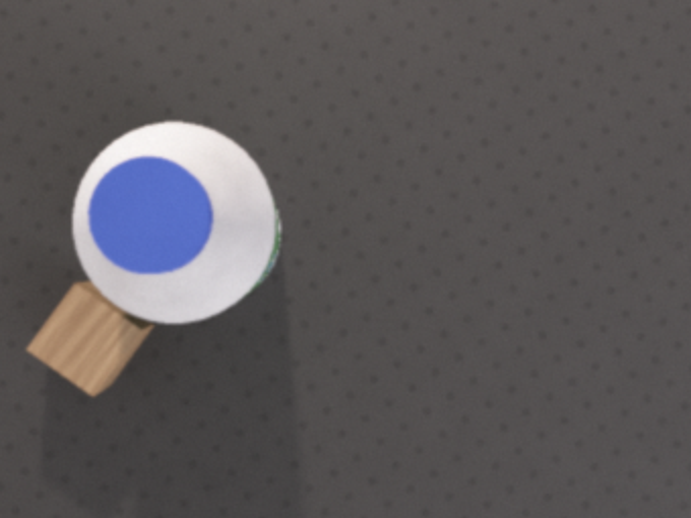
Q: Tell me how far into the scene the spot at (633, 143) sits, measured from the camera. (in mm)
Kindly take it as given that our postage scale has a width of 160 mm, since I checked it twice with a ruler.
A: 380 mm.
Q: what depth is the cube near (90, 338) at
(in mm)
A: 334 mm.
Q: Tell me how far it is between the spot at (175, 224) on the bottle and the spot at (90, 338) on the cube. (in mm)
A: 138 mm.
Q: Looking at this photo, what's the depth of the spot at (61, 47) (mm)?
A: 365 mm.
